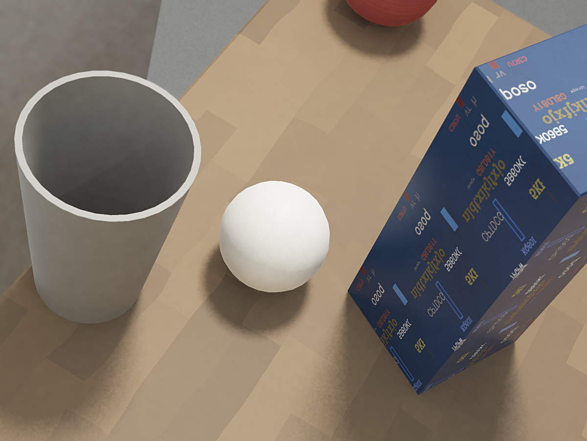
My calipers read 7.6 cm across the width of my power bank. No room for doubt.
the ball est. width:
6 cm
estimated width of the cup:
7 cm
